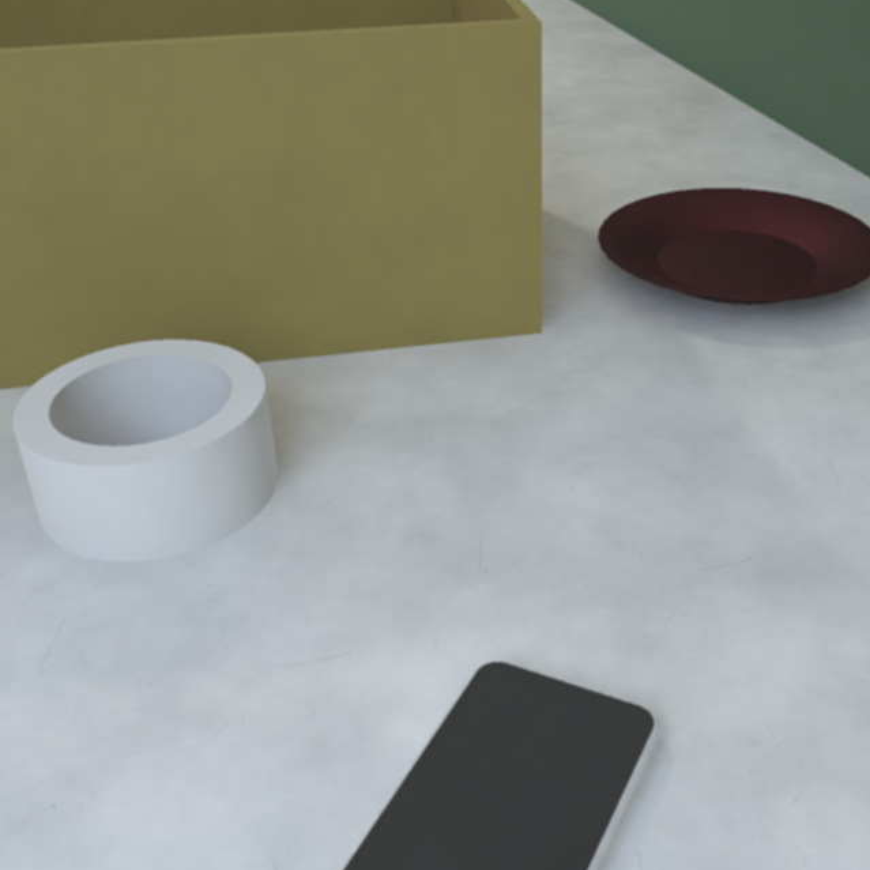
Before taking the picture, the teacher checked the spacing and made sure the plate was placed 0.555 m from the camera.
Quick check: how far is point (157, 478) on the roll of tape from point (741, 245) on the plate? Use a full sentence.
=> Going straight from point (157, 478) on the roll of tape to point (741, 245) on the plate covers 0.317 m.
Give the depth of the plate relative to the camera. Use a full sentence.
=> The z-distance from the camera to the plate is 0.555 m.
